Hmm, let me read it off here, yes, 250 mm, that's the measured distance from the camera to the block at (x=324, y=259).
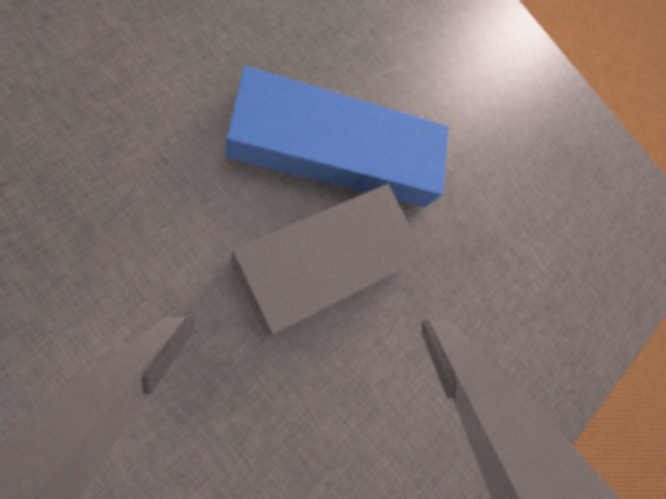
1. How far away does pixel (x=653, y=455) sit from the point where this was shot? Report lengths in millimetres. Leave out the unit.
1288
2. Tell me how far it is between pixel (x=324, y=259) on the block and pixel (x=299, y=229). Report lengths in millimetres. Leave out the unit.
22
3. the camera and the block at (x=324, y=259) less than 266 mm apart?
yes
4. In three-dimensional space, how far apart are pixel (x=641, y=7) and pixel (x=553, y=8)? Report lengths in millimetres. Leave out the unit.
430
